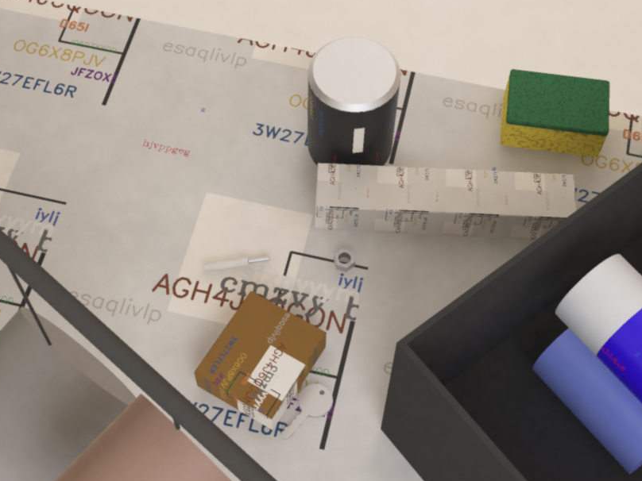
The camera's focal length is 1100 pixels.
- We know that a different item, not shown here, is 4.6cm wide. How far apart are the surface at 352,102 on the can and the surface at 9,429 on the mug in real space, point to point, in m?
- 0.391 m.
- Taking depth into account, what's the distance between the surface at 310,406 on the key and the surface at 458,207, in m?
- 0.201 m.
